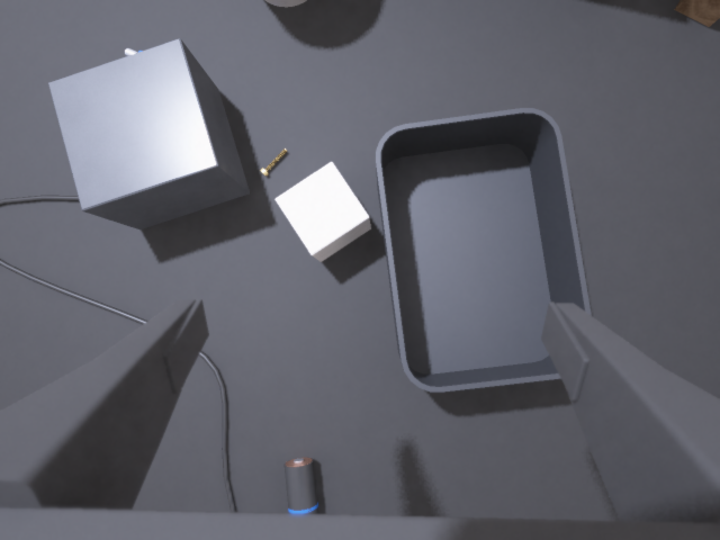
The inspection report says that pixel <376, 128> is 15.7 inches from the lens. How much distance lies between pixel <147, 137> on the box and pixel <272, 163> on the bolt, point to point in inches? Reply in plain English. Straight line: 4 inches.
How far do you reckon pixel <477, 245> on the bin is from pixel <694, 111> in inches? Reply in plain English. I get 8.4 inches.
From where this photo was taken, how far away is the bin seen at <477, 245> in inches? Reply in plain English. The camera is 15 inches from the bin seen at <477, 245>.
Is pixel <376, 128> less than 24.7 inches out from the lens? yep
